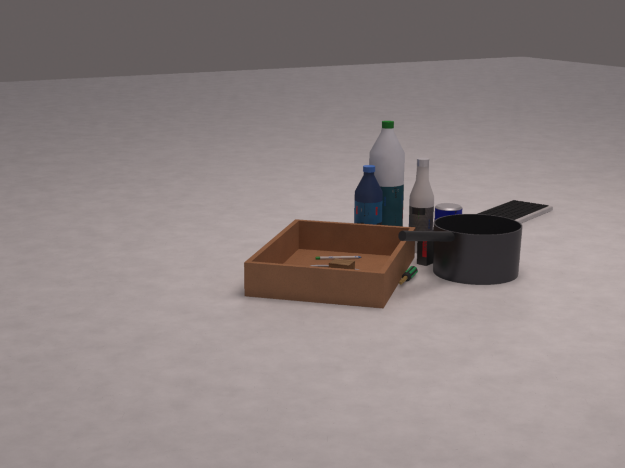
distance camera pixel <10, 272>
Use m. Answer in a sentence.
It's roughly 2.3 meters from the lens.

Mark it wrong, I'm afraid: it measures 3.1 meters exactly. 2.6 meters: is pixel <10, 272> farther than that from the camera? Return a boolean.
True

